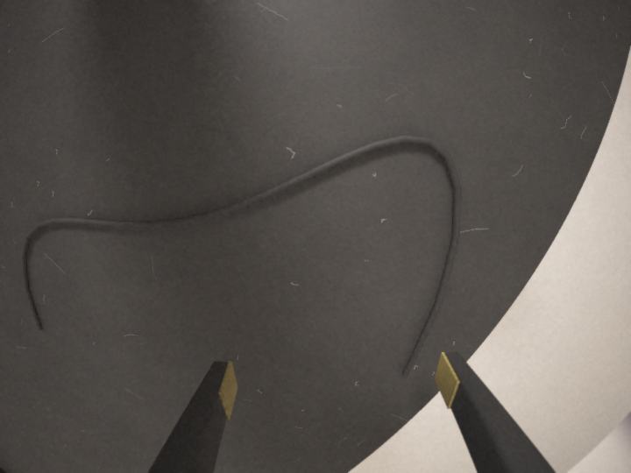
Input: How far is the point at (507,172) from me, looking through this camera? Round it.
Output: 0.13 meters
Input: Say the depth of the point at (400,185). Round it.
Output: 0.14 meters
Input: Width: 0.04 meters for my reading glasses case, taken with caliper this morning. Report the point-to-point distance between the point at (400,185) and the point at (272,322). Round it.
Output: 0.09 meters
